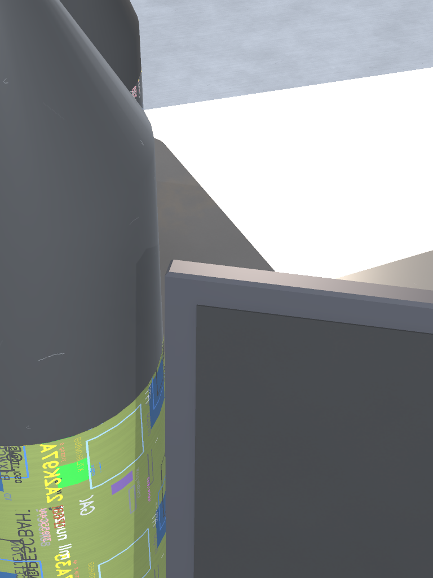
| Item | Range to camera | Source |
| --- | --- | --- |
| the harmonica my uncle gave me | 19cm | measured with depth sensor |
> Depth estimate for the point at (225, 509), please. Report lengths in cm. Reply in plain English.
Depth: 44.3cm.
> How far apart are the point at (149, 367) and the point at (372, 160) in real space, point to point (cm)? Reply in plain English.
I get 37.2cm.
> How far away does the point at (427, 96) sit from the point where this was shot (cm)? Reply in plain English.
Somewhere near 84.4cm.
